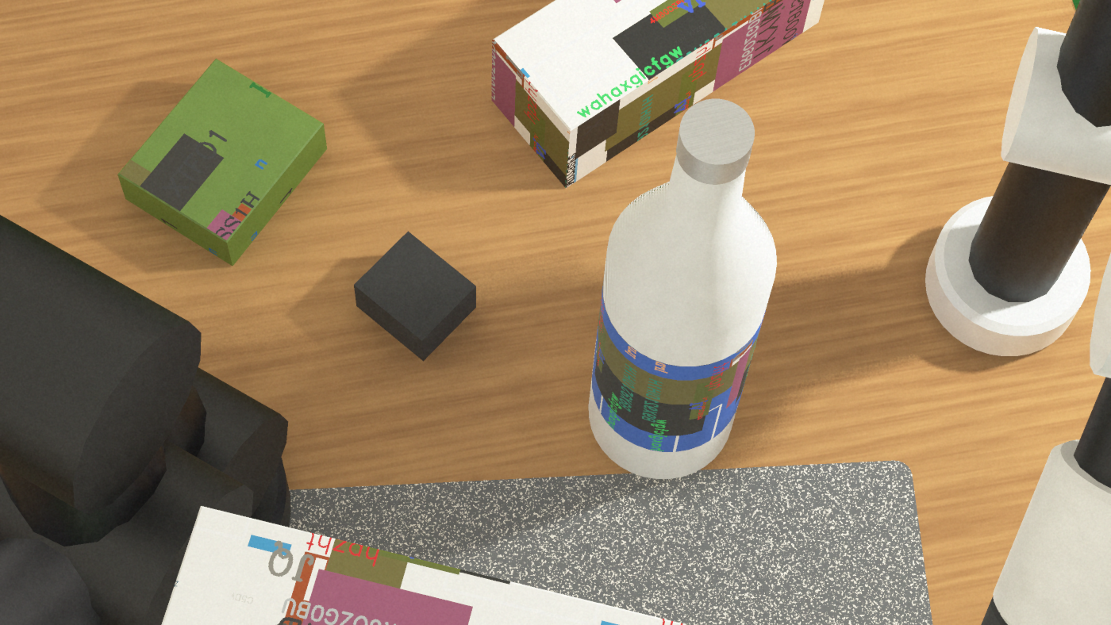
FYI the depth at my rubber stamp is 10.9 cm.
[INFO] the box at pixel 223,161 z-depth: 116.1 cm
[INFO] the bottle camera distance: 94.4 cm
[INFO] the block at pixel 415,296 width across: 5.4 cm
